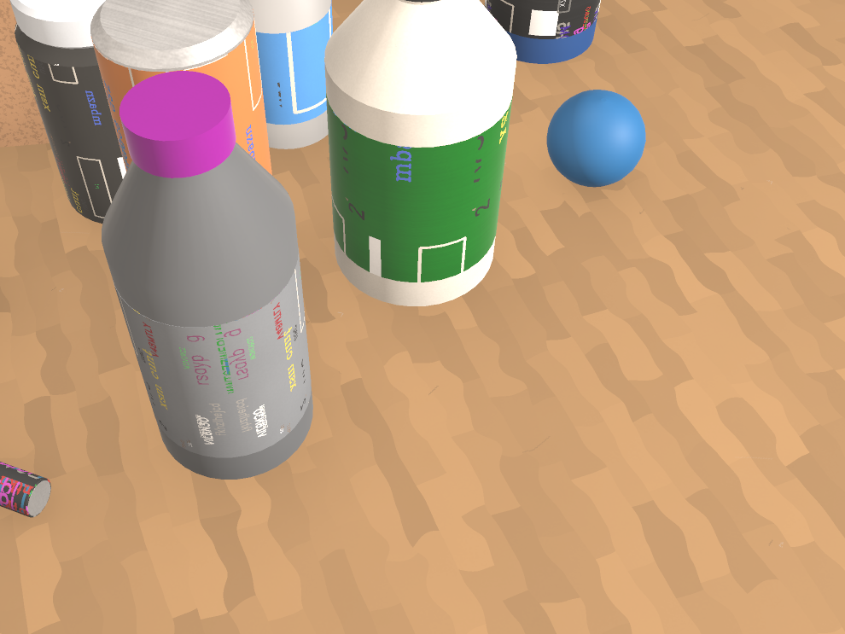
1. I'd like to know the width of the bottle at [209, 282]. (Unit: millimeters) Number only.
56
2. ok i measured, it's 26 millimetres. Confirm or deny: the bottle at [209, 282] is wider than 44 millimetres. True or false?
False.
